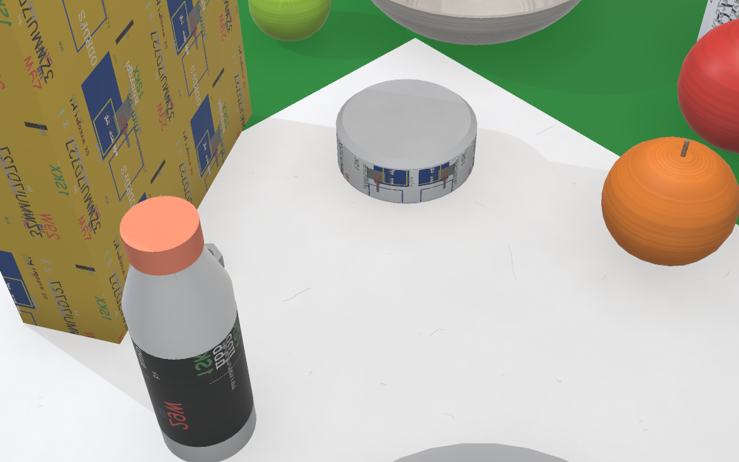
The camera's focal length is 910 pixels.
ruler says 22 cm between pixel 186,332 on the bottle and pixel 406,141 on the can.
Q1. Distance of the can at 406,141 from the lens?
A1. 53.6 cm

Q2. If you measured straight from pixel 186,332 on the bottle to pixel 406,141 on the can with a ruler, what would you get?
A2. 22 cm

